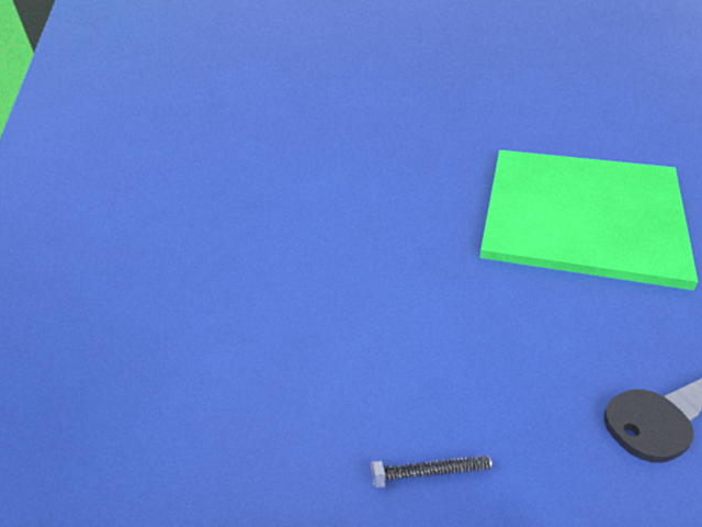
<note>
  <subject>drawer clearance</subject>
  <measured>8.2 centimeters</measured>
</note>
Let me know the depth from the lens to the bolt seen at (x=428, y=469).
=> around 15.4 centimeters
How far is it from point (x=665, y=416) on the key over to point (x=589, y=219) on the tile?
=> around 8.6 centimeters
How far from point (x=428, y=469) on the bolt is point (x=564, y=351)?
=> around 6.2 centimeters
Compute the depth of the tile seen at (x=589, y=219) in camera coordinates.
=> around 22.9 centimeters
